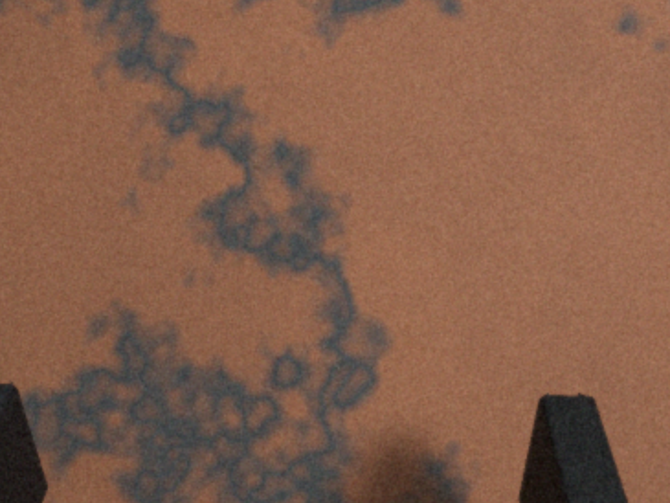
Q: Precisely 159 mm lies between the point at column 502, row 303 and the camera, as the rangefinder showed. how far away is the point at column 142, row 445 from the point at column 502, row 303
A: about 75 mm
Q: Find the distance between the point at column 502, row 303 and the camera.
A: 159 mm
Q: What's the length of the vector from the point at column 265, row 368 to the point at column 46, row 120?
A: about 65 mm
